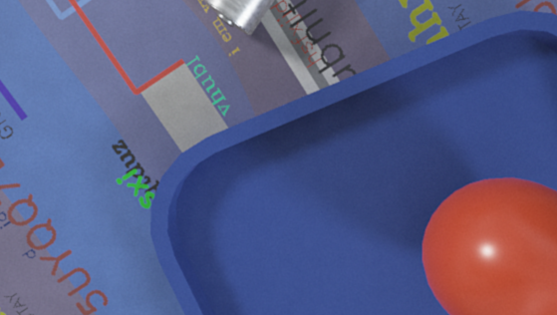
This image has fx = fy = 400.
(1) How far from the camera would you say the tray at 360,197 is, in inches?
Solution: 6.4in from the camera.
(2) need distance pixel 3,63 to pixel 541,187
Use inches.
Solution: Estimated: 8in.
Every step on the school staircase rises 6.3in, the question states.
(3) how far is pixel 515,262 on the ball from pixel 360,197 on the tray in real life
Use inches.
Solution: About 2.5in, straight-line.
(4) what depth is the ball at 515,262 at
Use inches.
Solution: 4.4in, roughly.
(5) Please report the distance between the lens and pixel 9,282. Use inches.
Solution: Approximately 6.9in.
